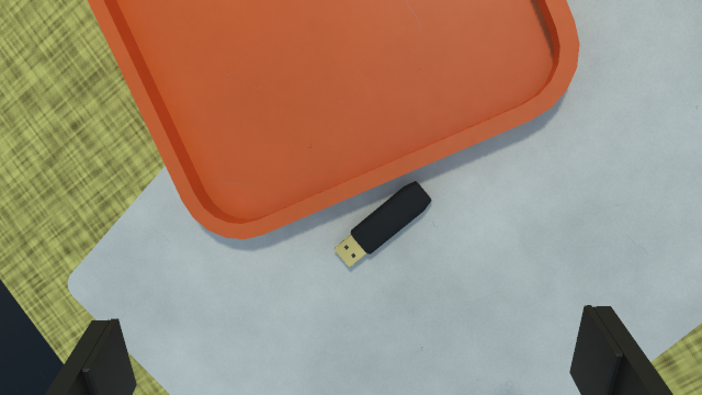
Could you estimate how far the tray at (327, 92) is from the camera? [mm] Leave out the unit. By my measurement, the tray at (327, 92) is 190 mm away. 190
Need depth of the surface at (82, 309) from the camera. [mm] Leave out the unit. 223
